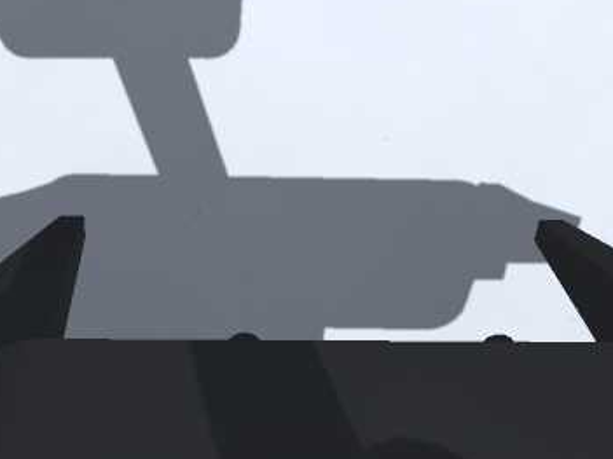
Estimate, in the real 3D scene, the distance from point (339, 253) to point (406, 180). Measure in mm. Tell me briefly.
About 26 mm apart.
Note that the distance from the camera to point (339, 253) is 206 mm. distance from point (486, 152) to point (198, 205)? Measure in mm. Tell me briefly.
Straight line: 70 mm.
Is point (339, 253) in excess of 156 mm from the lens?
Yes.
